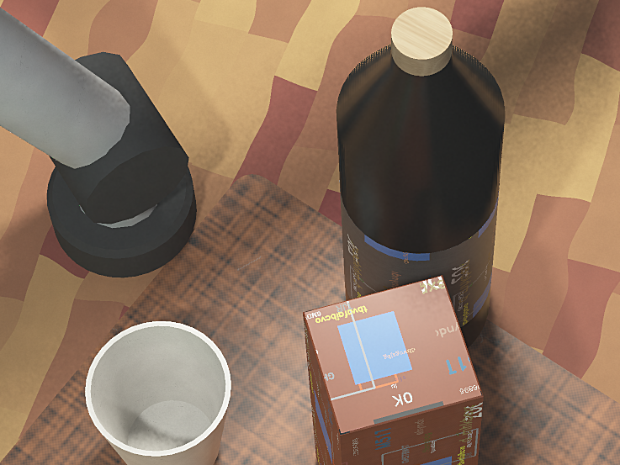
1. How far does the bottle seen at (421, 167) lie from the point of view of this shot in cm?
115 cm
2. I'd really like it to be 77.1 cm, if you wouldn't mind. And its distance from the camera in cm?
115 cm
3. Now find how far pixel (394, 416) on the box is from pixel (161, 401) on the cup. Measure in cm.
26.2 cm
